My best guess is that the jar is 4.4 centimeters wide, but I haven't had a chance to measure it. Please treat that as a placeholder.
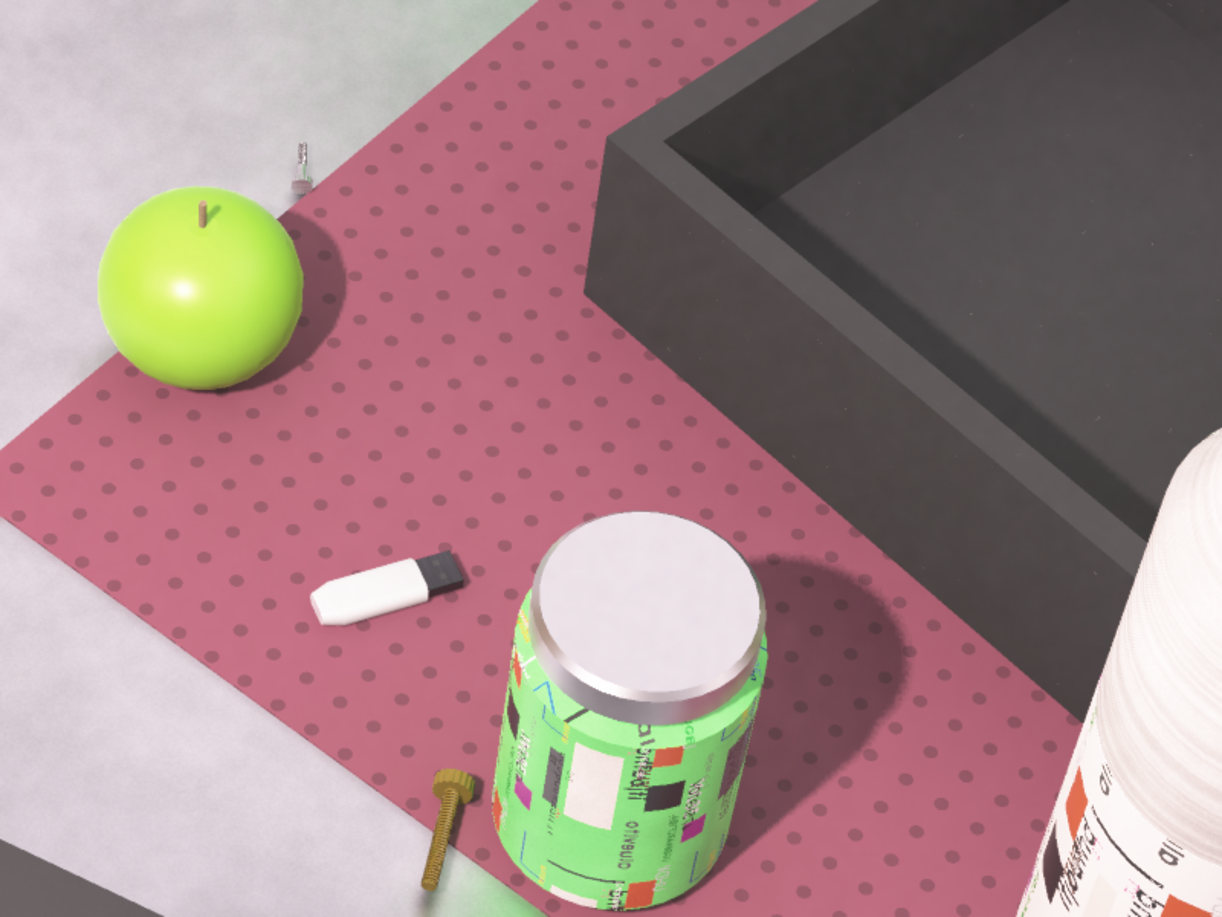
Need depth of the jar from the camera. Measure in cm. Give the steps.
True size ≈ 6.8 cm
Edge pixels: (507, 685), (750, 734)
Size in the image = √((750 - 507)² + (734 - 685)²) = 248 px
Focal length ≈ 3840 px
Distance from the camera = focal length · true size / size in the image = 3840 · 6.8 / 248 = 105.3 cm
